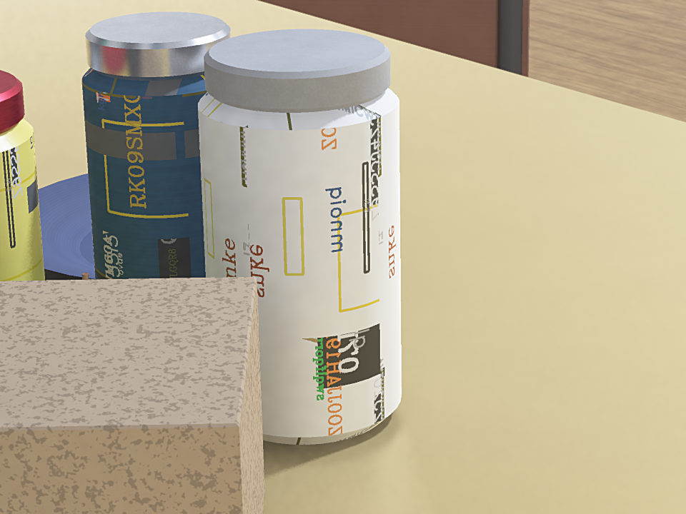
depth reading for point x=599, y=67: 495 centimetres
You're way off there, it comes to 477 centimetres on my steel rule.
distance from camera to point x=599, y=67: 477 centimetres
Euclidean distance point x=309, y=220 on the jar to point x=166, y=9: 74 centimetres
